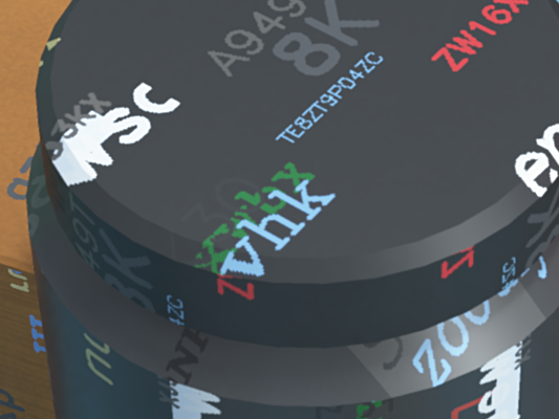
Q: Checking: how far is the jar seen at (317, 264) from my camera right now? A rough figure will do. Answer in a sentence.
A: The jar seen at (317, 264) sits about 0.29 m away.
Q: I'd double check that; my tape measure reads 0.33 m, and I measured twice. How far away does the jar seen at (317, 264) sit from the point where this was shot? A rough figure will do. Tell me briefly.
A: From what you told me, 0.33 m.
